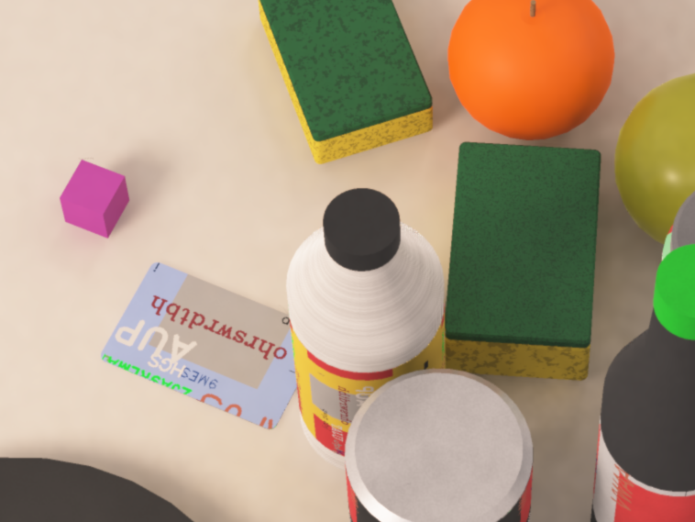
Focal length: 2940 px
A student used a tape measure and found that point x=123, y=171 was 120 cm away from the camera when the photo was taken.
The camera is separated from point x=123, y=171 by 120 cm.
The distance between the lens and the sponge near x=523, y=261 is 113 cm.
